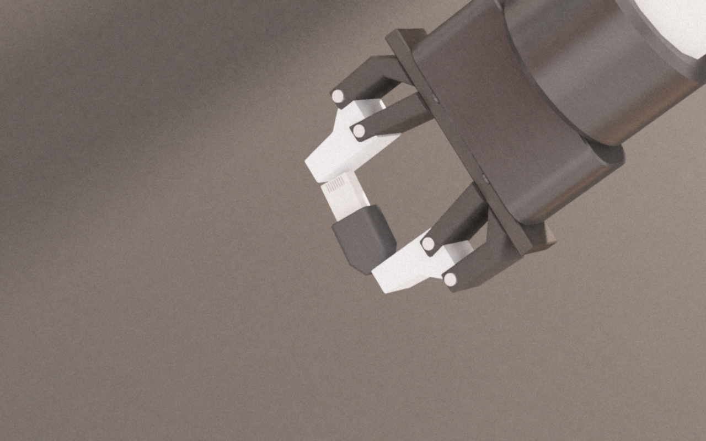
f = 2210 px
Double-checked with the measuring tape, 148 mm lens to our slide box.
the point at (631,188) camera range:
1000 mm
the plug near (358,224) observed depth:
800 mm
